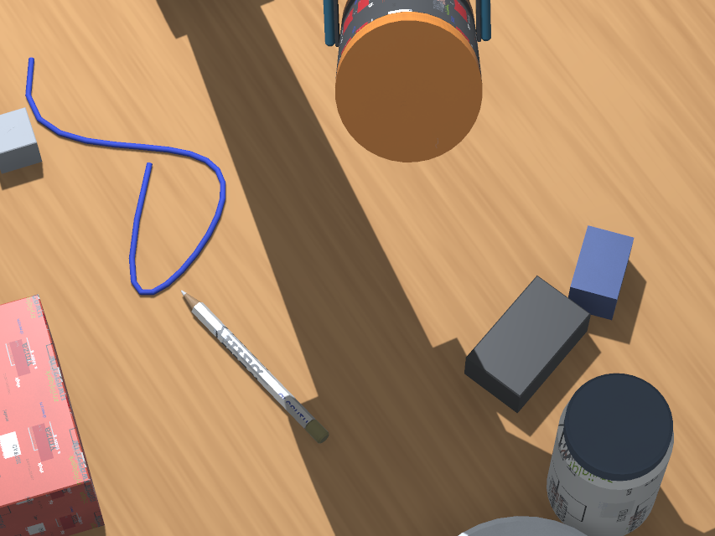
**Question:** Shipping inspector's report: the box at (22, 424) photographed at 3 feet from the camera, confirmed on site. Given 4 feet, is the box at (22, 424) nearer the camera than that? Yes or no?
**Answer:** yes

